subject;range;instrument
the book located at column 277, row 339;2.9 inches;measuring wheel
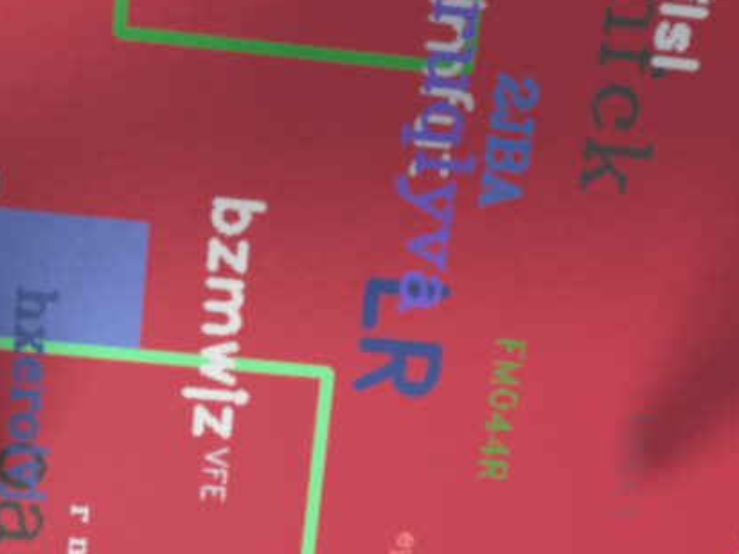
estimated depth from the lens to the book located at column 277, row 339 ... 2.9 inches
